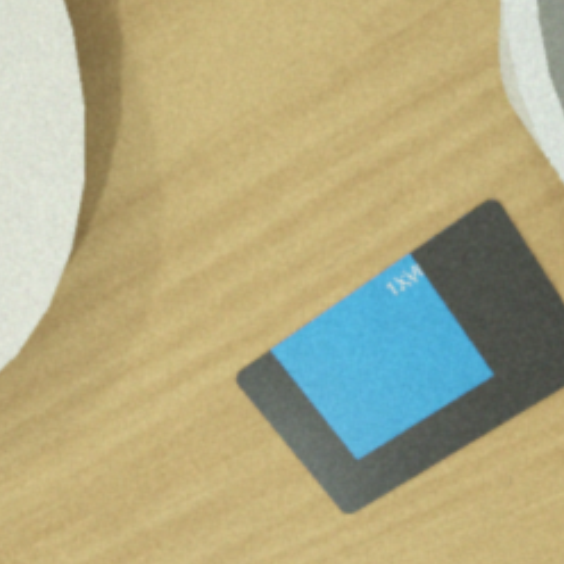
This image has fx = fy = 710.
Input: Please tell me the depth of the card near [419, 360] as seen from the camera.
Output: Roughly 18.7 cm from the viewpoint.
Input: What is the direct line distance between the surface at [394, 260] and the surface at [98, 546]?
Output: That's roughly 12.8 cm.
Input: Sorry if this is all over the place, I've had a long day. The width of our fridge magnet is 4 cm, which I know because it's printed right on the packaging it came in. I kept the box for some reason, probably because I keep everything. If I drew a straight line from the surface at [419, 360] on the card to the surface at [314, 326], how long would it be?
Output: About 3 cm.
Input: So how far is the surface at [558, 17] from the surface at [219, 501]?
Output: It comes to 15.6 cm.
